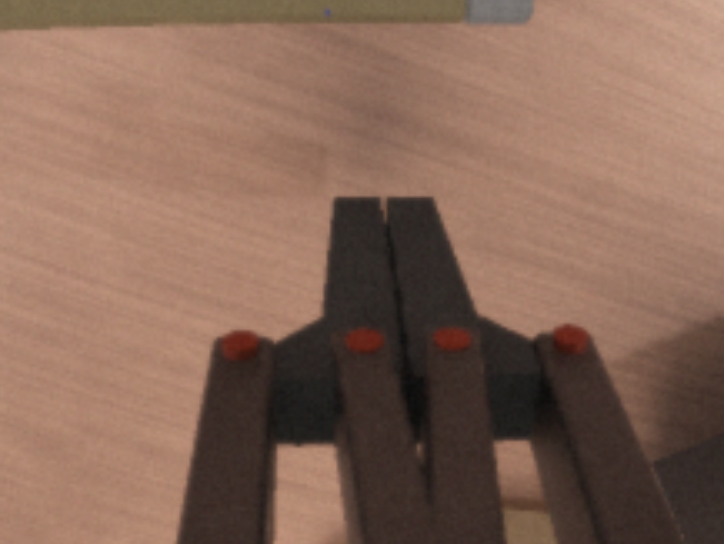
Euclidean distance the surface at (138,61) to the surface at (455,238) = 7 cm.
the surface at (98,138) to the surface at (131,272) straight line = 2.9 cm.
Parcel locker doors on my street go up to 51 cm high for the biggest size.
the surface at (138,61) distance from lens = 15.4 cm.
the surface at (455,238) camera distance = 17.3 cm.
